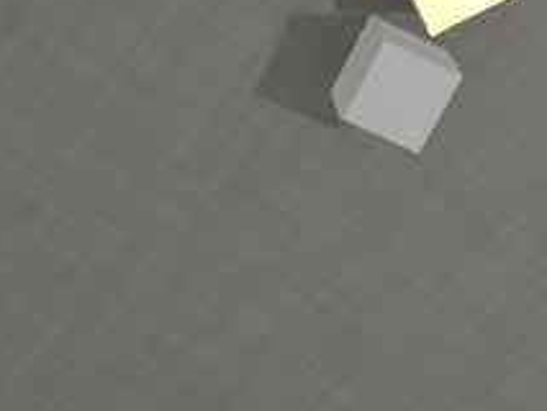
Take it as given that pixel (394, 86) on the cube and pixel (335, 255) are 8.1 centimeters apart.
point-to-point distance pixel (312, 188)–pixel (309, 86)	3.8 centimeters
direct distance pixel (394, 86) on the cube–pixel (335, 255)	8.1 centimeters
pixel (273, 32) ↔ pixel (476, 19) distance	6.9 centimeters
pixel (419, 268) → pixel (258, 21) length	11.1 centimeters
